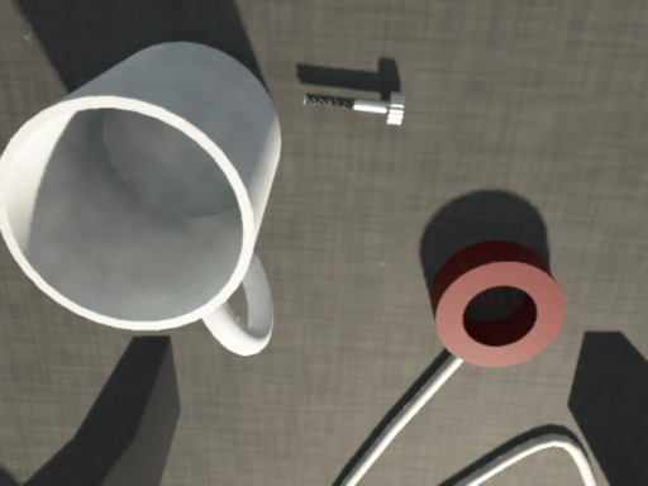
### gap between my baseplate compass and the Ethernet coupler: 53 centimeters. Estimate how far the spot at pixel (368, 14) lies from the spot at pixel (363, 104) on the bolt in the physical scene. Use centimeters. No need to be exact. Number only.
3

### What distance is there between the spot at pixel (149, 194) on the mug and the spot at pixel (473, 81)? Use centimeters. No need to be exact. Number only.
14

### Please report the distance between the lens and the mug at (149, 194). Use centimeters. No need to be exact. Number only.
26

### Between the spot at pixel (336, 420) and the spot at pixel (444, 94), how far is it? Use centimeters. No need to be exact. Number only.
18

